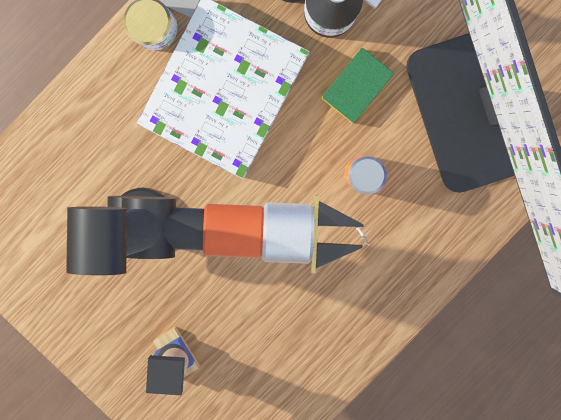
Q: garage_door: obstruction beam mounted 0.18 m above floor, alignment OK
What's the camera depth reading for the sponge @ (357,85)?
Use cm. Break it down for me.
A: Actual size ≈ 9.4 cm
Opposite edges: (337, 111), (378, 60)
Size in the image = √((378 - 337)² + (111 - 60)²) = 65 px
Focal length ≈ 1360 px
Distance = focal length · actual size / size in the image = 1360 · 9.4 / 65 = 196.7 cm
